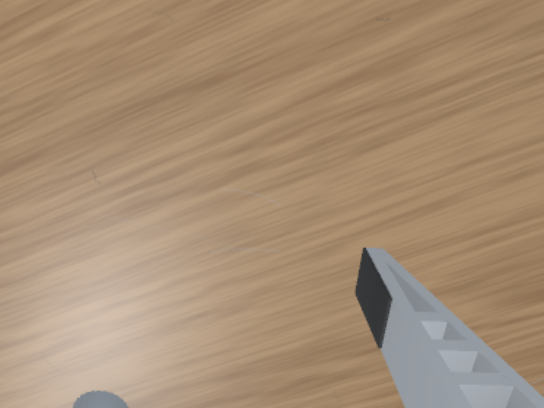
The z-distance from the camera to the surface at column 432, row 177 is 205 mm.
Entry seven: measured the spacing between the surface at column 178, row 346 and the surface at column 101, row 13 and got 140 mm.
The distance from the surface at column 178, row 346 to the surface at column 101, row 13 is 140 mm.
